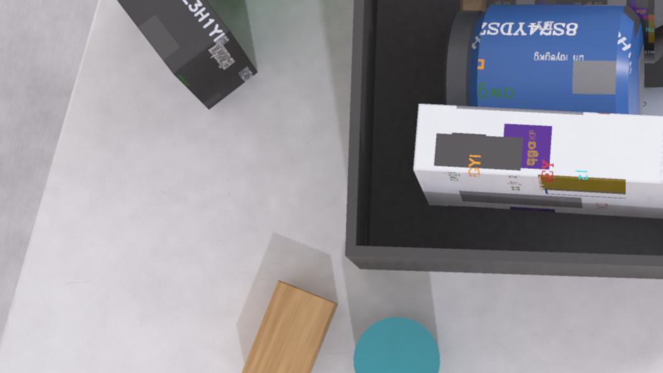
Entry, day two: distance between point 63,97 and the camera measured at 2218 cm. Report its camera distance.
I think there's been a mix-up: it looks like 2218 mm, not 2218 cm.

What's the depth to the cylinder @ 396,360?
Roughly 1247 mm.

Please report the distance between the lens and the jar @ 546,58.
Roughly 1134 mm.

